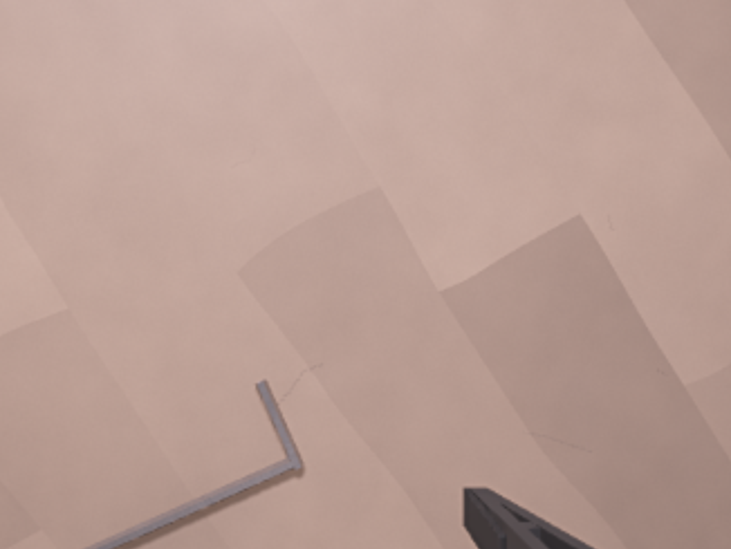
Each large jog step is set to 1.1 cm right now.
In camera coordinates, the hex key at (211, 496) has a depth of 21.7 cm.
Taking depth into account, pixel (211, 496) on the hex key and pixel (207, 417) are 2.6 cm apart.
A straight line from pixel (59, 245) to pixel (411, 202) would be 12.1 cm long.
